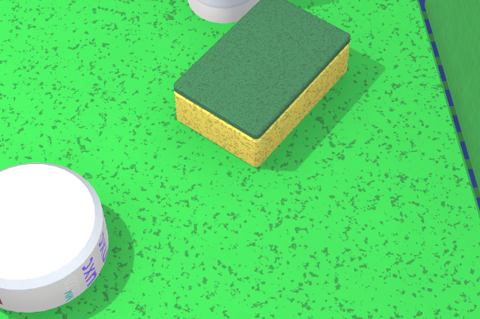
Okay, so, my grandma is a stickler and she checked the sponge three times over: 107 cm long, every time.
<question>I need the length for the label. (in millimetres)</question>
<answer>That 107 cm doesn't fit this picture. I'd estimate 107 millimetres.</answer>
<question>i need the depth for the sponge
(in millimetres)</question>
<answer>~624 millimetres</answer>
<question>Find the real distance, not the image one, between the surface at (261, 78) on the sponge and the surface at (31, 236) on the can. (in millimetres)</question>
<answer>~172 millimetres</answer>
